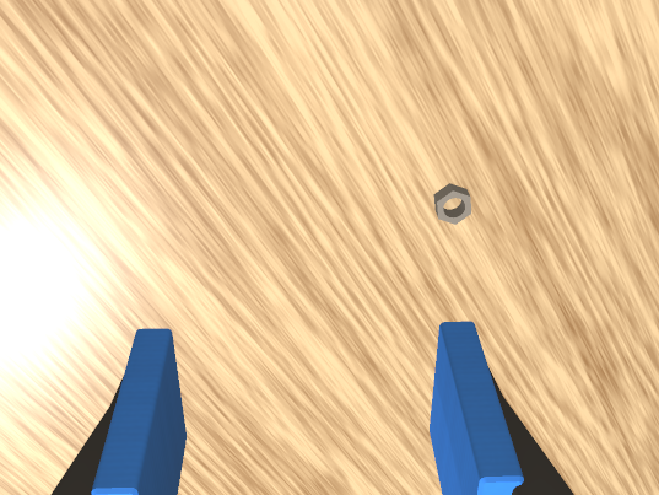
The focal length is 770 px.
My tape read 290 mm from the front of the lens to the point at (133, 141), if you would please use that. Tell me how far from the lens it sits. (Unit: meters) 0.29 meters
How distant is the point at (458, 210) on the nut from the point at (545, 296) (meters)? 0.063 meters
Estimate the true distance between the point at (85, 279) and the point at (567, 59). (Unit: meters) 0.21 meters
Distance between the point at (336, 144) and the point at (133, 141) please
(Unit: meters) 0.077 meters
